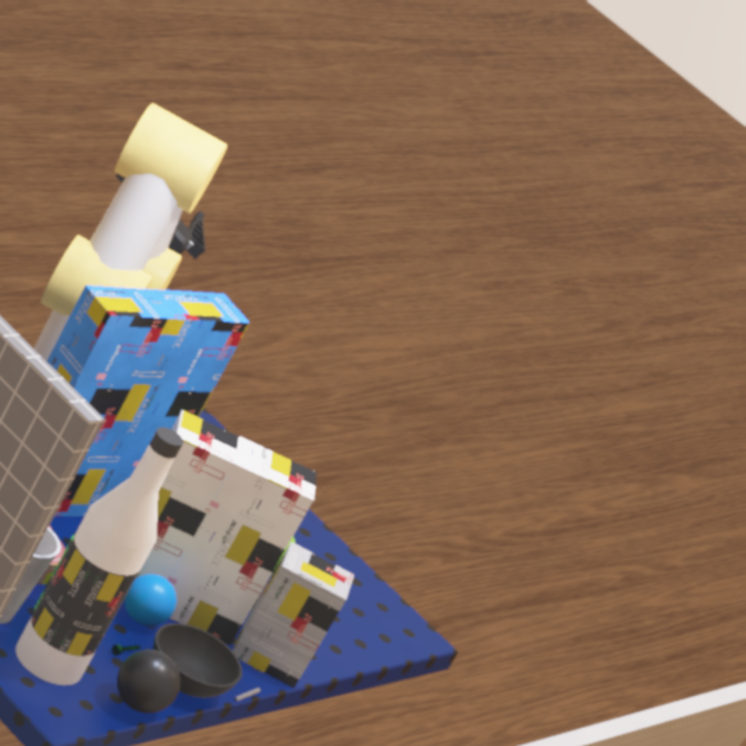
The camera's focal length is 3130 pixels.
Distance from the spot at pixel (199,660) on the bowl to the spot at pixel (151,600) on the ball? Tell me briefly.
approx 0.3ft

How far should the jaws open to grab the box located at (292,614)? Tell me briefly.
roughly 0.3ft

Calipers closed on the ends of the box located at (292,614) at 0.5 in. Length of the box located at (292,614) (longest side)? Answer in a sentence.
0.5 in can't be right. It looks like about 0.5ft.

